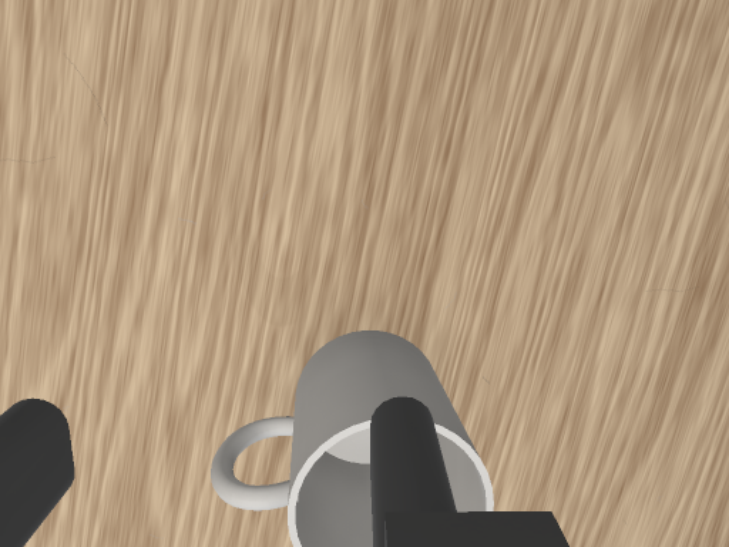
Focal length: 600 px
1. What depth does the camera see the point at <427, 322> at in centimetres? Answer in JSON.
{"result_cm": 33.2}
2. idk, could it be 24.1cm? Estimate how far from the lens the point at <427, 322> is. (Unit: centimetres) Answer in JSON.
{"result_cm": 33.2}
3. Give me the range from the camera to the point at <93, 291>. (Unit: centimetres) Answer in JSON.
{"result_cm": 31.3}
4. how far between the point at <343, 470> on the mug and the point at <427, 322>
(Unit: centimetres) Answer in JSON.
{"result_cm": 9.4}
